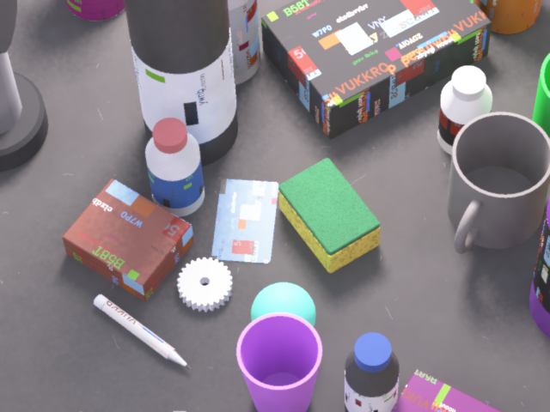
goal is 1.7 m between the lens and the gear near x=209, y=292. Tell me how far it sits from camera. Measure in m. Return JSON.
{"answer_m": 1.6}

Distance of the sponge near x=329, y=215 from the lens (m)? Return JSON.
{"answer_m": 1.6}

